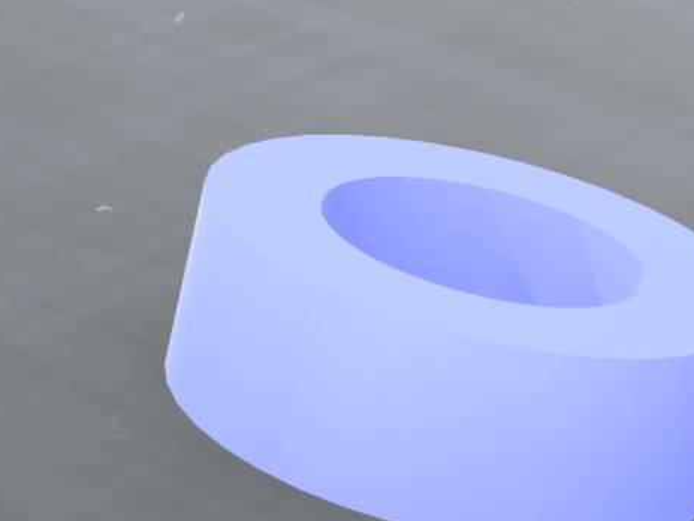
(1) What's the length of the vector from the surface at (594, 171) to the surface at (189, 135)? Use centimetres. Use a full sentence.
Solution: As the crow flies, the surface at (594, 171) to the surface at (189, 135) is 5.3 cm.
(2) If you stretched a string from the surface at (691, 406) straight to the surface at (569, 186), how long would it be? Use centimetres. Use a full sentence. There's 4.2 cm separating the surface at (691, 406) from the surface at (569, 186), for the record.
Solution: Between the surface at (691, 406) and the surface at (569, 186), the distance is 4.2 cm.
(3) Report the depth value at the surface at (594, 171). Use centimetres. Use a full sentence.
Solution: The surface at (594, 171) sits 43.4 cm from the camera.
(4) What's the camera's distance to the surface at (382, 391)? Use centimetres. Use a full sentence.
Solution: The surface at (382, 391) has a depth from the camera of 31.8 cm.
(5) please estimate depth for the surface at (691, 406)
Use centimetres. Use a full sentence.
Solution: Seen from the camera, the surface at (691, 406) lies at a depth of 32.7 cm.
